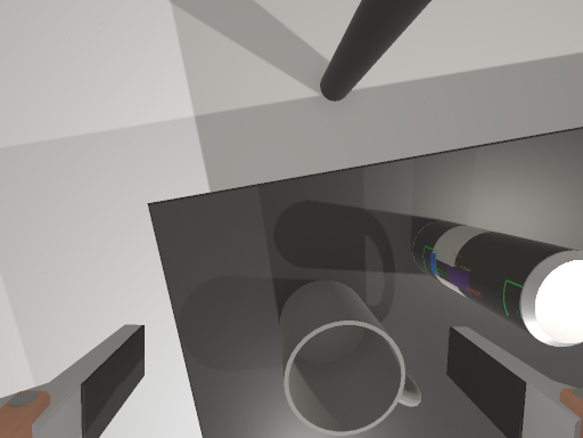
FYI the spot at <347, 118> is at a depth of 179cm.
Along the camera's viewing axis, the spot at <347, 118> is 179cm out.
